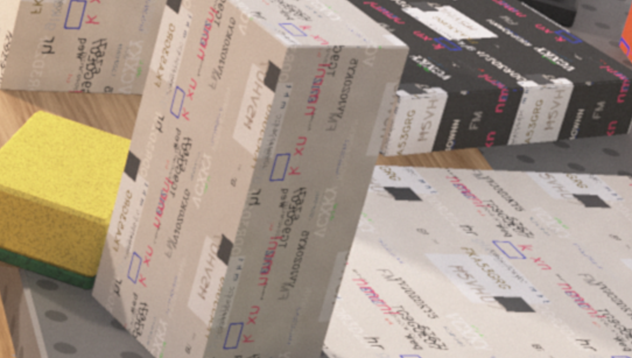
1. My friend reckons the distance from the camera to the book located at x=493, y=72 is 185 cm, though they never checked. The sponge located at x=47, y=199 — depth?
About 139 cm
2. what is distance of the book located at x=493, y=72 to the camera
About 170 cm
